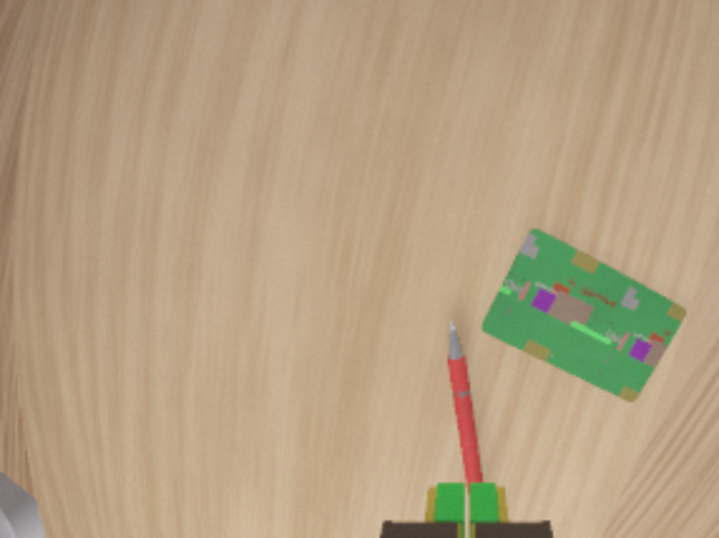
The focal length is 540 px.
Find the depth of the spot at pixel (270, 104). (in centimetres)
I'd estimate 24.7 cm.
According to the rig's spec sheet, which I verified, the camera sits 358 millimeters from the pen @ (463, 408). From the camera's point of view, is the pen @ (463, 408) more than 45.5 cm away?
no
